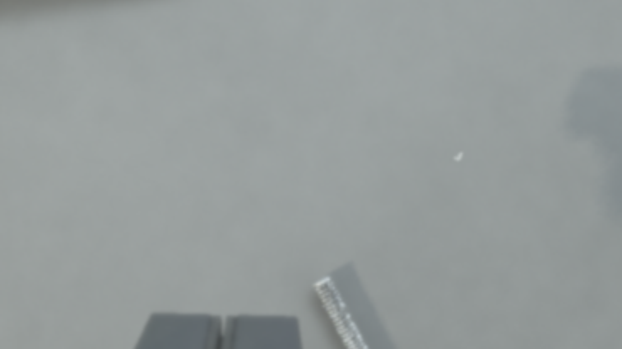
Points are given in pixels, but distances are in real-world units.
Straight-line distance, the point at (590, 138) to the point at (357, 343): 116 millimeters.
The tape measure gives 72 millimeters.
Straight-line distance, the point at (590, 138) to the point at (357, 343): 72 millimeters.
